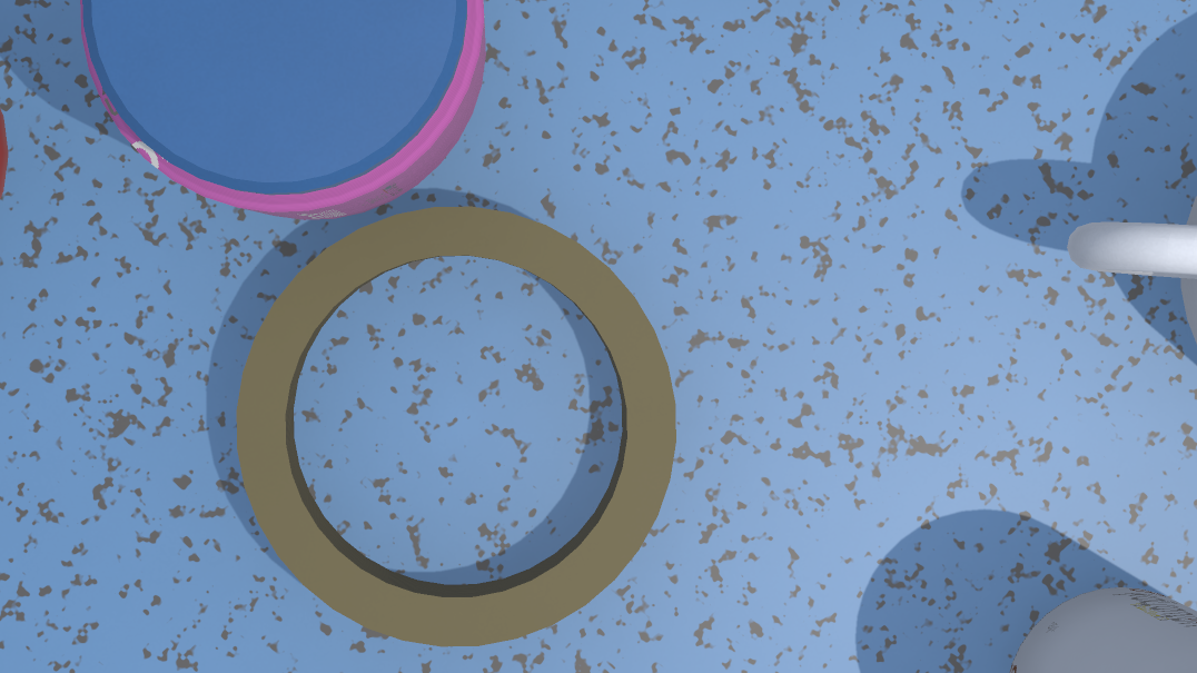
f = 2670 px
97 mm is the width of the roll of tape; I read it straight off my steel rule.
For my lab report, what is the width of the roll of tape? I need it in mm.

97 mm wide.

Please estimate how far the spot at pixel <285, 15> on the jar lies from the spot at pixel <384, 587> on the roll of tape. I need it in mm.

Straight line: 149 mm.

